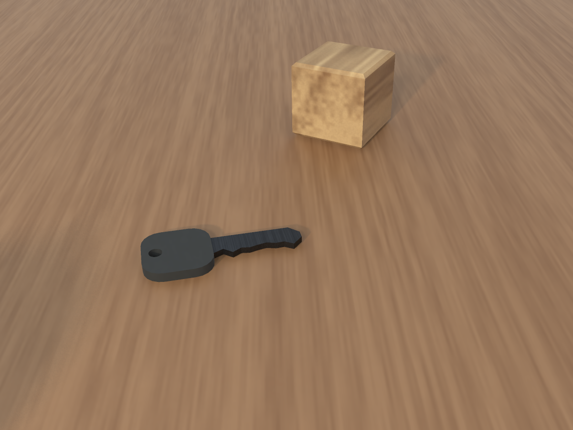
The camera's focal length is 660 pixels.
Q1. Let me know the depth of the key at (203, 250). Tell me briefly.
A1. 8 in.

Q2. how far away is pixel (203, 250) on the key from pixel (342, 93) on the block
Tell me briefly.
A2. Around 3 in, point to point.

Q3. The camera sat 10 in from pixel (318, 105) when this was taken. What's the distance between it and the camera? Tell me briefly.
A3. That's 10 in.

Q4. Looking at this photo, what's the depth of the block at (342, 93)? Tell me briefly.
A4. The camera is 10 in from the block at (342, 93).

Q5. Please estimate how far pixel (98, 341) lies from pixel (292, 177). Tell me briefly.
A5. Straight line: 4 in.

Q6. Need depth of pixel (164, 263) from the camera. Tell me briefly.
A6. 8 in from the camera.

